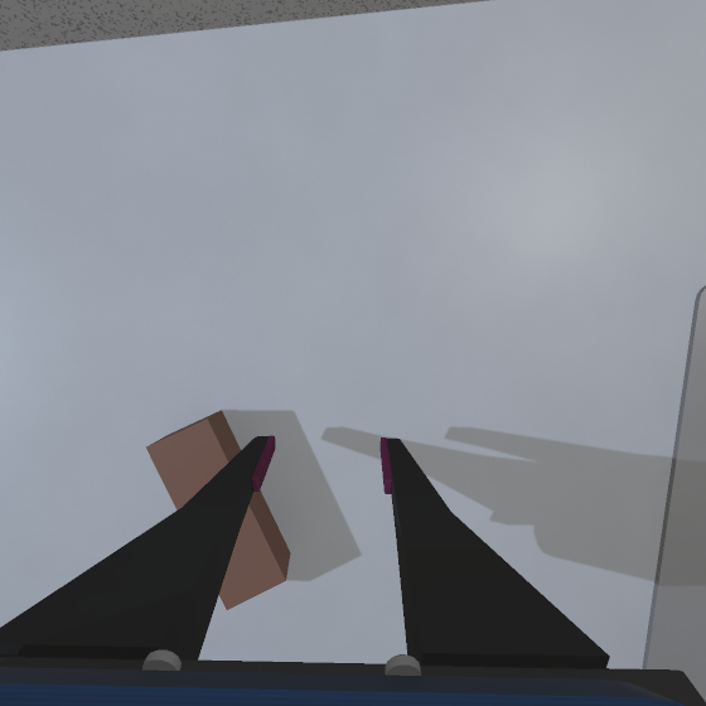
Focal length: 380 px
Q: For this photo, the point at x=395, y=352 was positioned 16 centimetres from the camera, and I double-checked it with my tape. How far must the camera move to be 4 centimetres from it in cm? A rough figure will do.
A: 12 centimetres.
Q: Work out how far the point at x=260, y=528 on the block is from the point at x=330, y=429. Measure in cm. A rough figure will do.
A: 5 centimetres.
